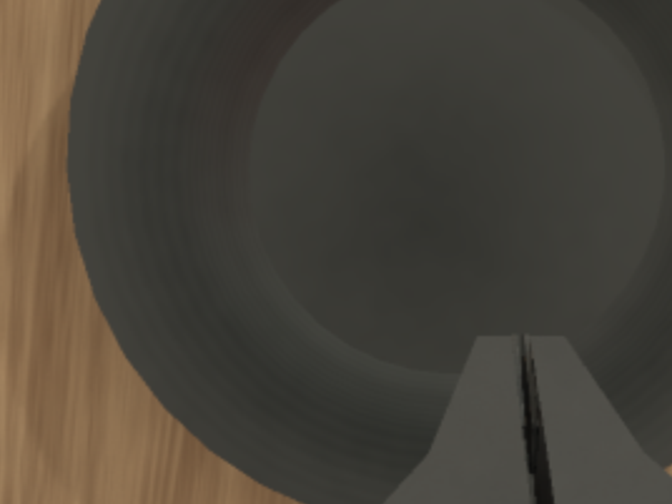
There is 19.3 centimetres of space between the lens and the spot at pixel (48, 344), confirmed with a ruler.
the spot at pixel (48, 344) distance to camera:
19.3 centimetres
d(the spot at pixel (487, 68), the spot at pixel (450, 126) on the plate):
1.2 centimetres
